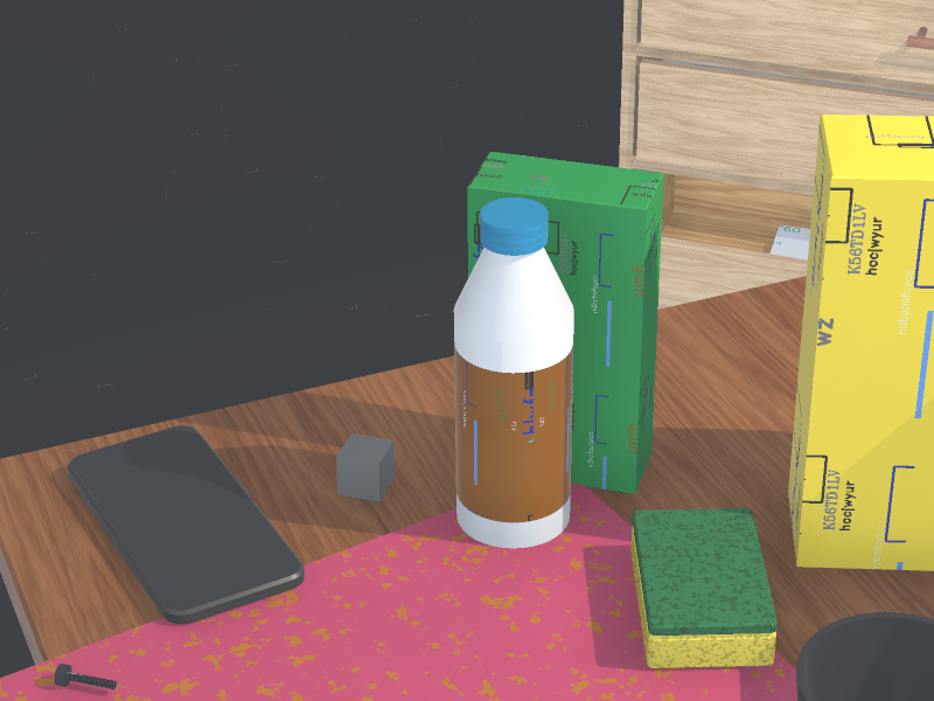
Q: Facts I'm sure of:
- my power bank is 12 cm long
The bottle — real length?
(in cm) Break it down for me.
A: Depth ≈ 99.1 cm
Edge pixels: (514, 198), (514, 547)
Apparent size = 547 − 198 = 349 px
Focal length ≈ 2170 px
Actual size = depth × apparent size ÷ focal length = 99.1 × 349 ÷ 2170 = 15.9 cm
